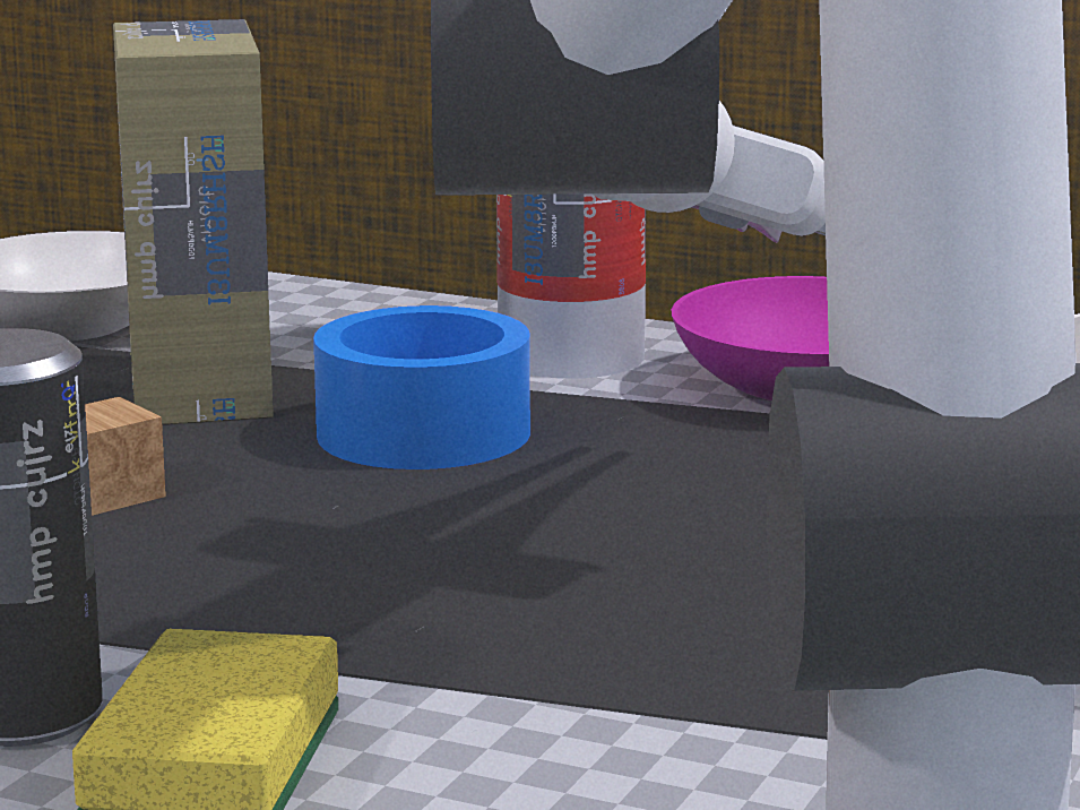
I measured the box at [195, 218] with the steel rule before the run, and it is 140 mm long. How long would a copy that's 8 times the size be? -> 1120 mm
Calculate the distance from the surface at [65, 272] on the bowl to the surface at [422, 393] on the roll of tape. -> Roughly 256 mm
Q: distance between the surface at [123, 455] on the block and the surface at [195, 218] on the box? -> Roughly 99 mm
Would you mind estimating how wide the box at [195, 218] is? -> Roughly 46 mm
